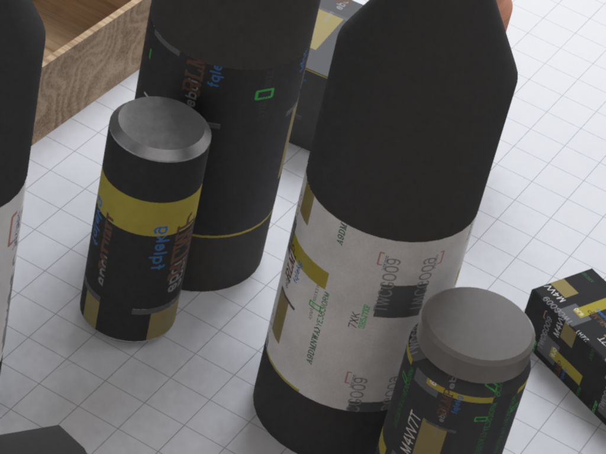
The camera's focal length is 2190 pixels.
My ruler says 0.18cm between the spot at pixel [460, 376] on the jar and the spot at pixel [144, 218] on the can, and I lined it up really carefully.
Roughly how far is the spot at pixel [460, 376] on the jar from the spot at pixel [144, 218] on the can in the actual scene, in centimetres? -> Roughly 20.3cm. The 0.18cm figure must have the wrong number or unit.
